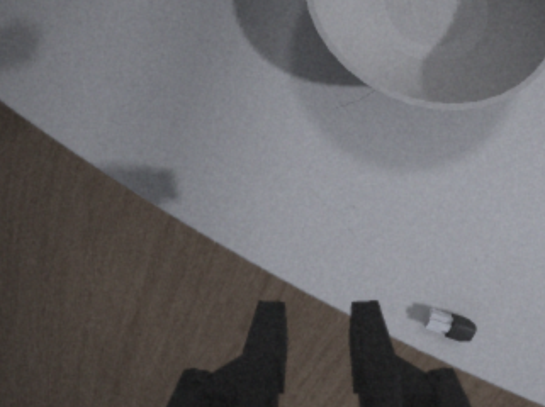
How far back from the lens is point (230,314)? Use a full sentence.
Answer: The scene depth at point (230,314) is 97.9 cm.
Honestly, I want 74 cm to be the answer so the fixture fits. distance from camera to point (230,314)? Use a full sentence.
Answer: In camera coordinates, point (230,314) has a depth of 97.9 cm.
